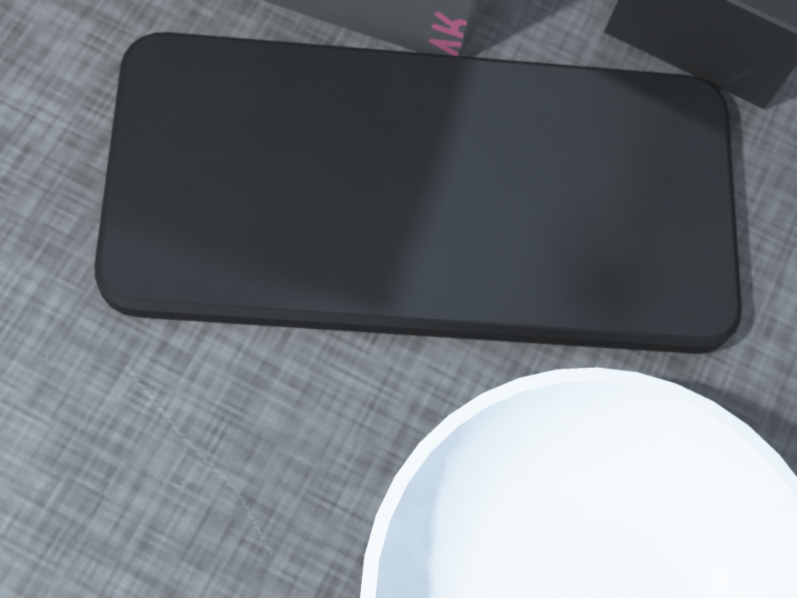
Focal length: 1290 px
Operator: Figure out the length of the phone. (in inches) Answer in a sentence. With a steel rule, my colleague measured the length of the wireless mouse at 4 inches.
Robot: The span of the phone along its longest direction is 6 inches.
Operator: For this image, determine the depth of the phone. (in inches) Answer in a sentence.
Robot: The phone is at a depth of 12.3 inches.
